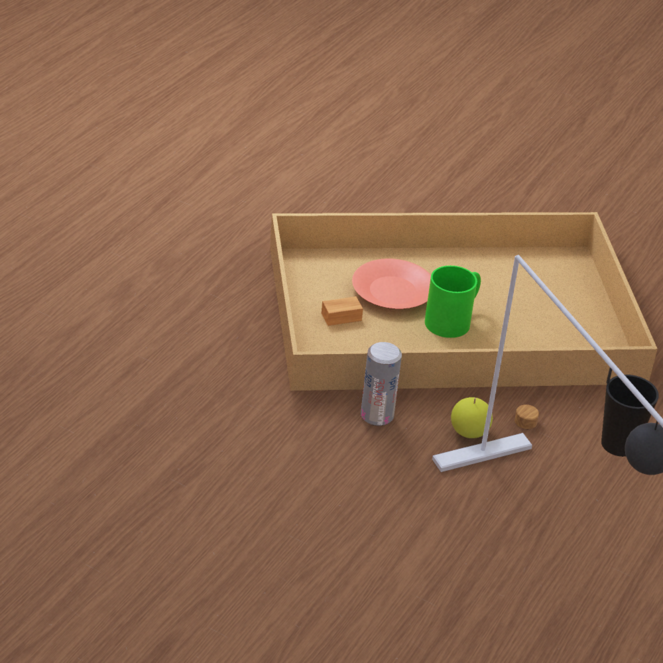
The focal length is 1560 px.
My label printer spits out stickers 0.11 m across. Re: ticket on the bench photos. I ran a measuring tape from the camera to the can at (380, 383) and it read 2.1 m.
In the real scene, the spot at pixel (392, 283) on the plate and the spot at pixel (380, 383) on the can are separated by 0.34 m, point to point.
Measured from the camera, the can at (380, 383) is 2.1 m away.
